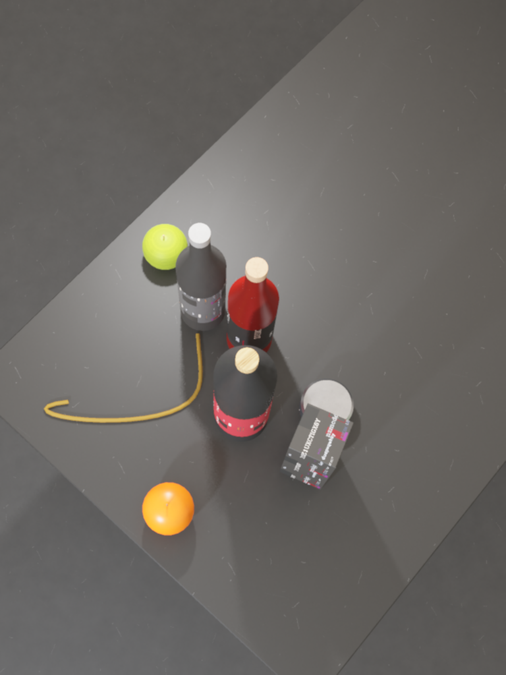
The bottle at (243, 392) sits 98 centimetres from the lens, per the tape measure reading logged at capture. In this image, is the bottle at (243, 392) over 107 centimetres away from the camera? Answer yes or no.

No

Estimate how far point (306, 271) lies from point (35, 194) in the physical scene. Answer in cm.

86.9

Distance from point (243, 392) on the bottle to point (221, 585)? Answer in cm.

29

